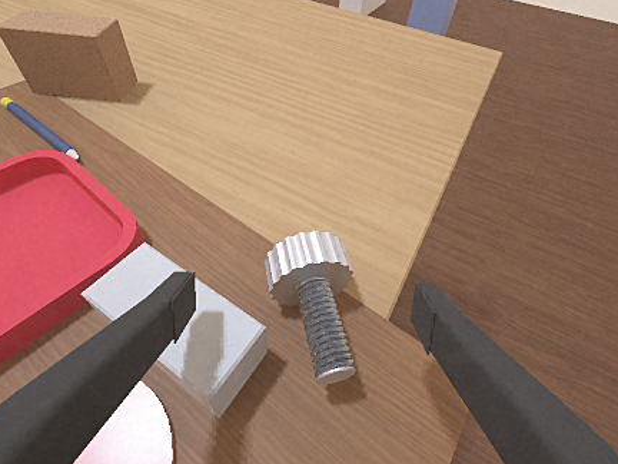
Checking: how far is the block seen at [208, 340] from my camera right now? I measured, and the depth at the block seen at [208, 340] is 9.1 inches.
9.1 inches

